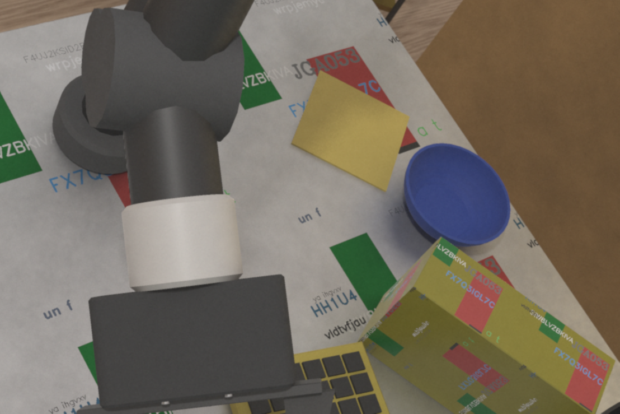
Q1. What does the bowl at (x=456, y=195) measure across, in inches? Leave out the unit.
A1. 4.2

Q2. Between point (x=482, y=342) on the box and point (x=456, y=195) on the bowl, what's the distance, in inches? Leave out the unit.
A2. 9.2

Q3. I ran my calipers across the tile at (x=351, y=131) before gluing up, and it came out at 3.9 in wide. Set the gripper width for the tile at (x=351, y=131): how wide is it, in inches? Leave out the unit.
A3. 3.9

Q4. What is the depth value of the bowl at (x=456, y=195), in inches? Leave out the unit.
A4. 44.3

